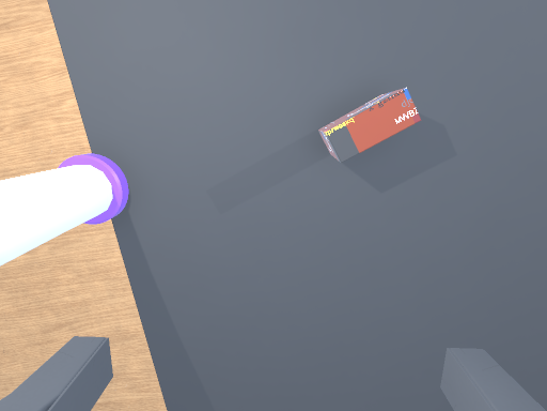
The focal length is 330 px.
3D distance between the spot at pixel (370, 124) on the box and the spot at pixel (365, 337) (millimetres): 312
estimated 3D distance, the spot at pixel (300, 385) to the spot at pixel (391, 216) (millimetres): 288
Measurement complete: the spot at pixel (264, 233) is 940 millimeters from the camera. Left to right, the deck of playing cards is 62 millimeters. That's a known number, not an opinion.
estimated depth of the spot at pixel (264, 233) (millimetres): 940
